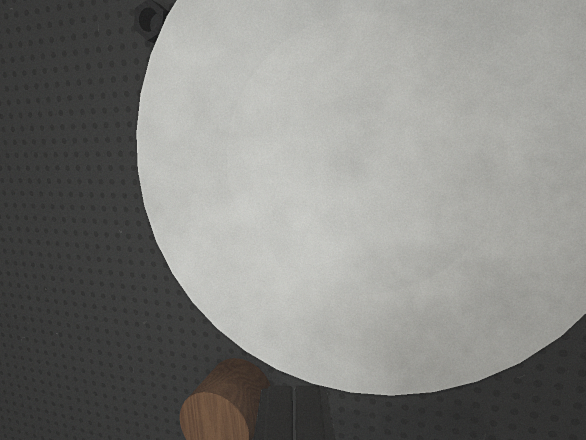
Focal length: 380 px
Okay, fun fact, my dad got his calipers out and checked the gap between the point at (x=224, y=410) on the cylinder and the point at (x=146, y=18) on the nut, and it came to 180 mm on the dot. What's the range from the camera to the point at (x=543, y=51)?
Approx. 130 mm.
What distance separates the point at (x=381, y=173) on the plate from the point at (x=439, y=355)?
Approx. 78 mm.
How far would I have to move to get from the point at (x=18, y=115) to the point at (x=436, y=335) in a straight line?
Approx. 242 mm.
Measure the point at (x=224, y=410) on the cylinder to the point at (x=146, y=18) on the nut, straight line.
180 mm.
